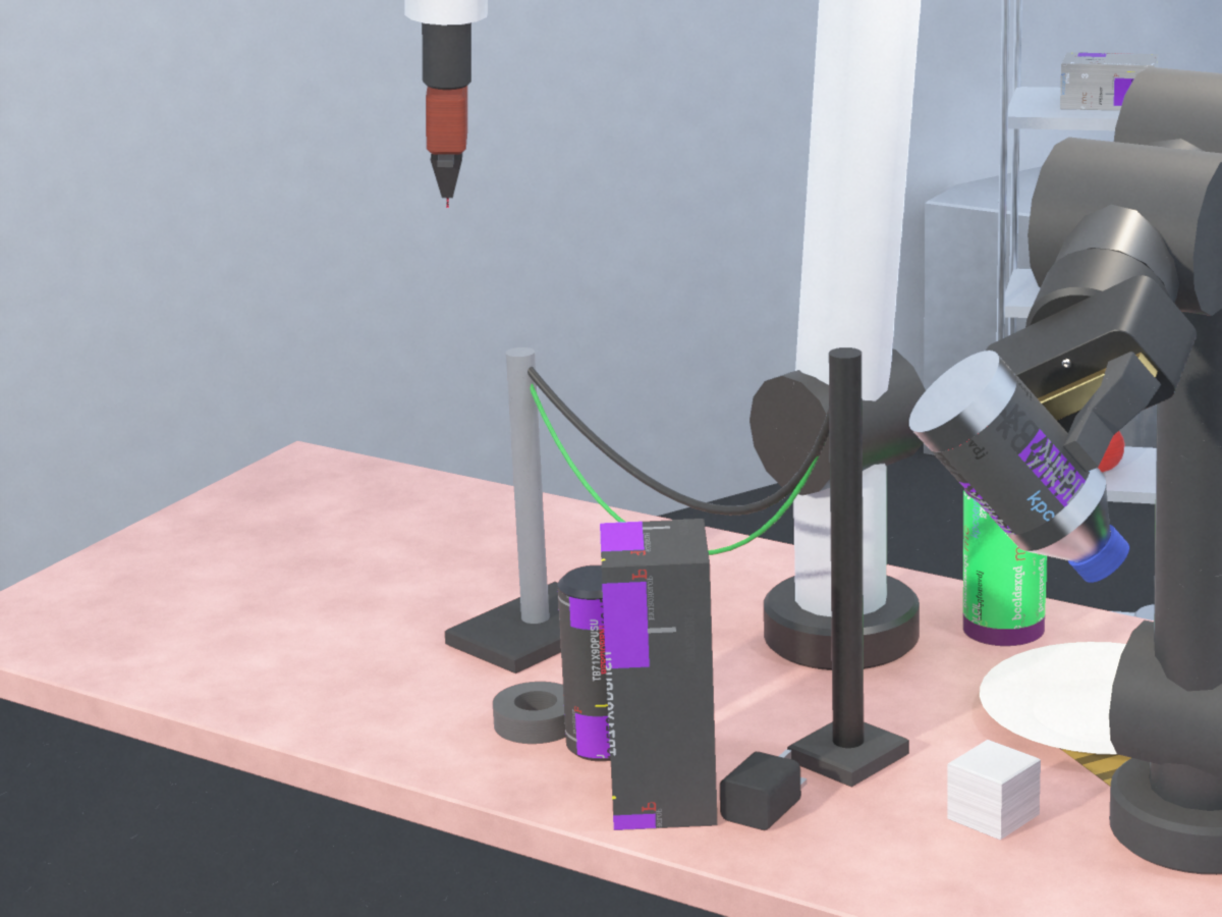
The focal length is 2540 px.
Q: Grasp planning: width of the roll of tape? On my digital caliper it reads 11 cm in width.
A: 11 cm
